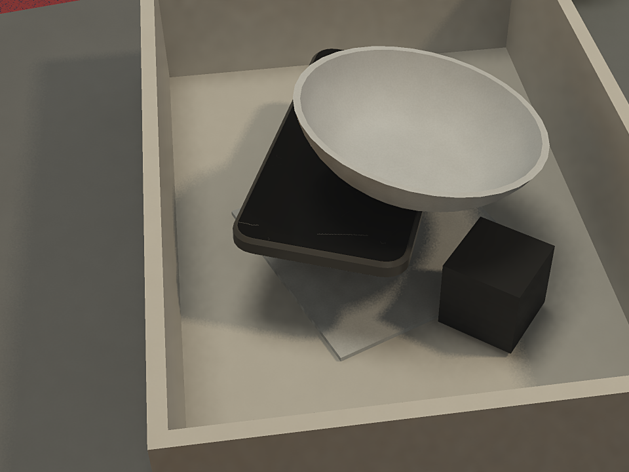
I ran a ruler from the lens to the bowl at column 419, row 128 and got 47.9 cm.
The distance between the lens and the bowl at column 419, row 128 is 47.9 cm.
